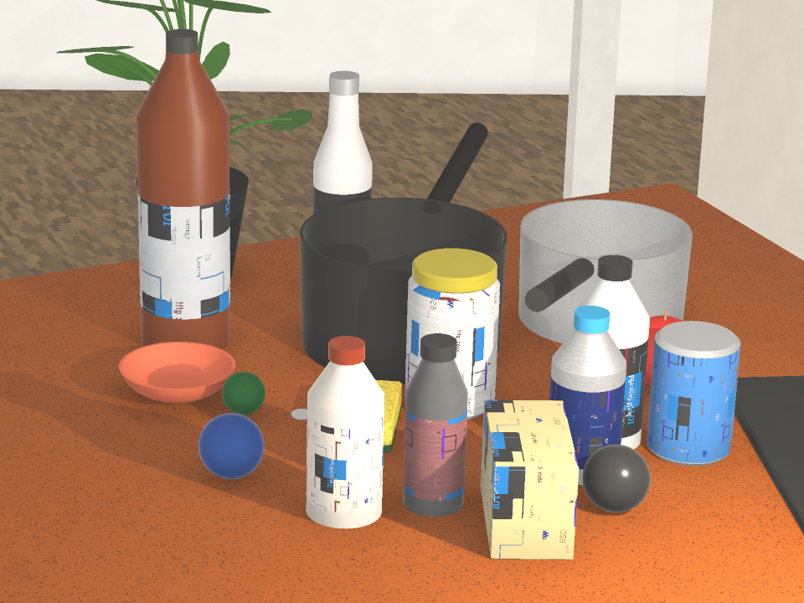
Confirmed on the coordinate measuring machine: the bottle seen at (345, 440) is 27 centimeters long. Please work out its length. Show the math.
Actual size = 27.0 cm, as given
There's nothing to calculate: the length is 27.0 cm.
